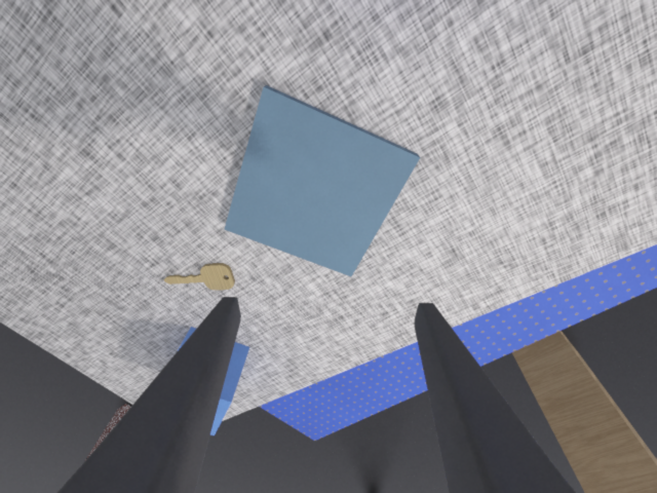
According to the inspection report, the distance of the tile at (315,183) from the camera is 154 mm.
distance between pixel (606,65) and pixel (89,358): 347 mm
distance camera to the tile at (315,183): 154 mm
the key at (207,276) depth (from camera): 193 mm
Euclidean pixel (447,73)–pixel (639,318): 1563 mm
